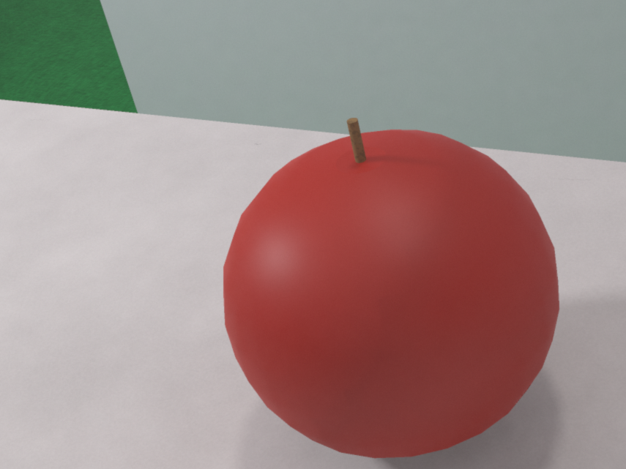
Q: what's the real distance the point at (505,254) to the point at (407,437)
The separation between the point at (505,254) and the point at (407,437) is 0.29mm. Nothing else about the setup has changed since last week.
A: 0.29mm can't be right. It looks like about 45mm.
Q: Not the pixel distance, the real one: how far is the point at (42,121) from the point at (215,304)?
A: 184mm
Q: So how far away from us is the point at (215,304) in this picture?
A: 342mm
